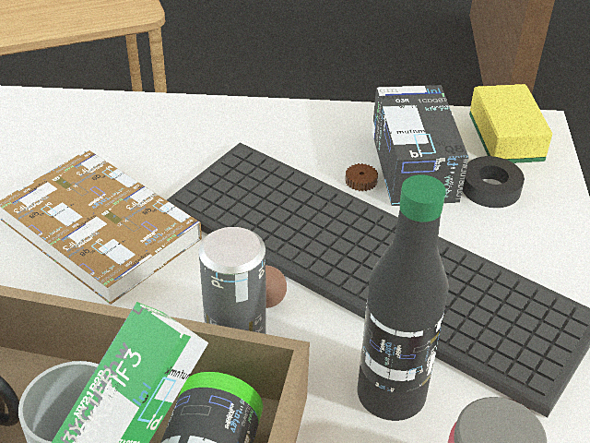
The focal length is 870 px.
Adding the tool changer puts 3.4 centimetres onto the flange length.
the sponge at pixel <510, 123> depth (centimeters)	97.2
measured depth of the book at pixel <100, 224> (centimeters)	86.2
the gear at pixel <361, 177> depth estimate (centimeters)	94.4
